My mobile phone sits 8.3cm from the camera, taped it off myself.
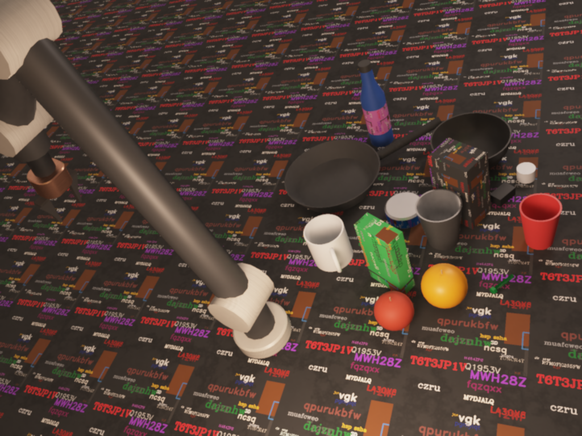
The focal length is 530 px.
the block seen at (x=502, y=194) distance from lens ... 112cm
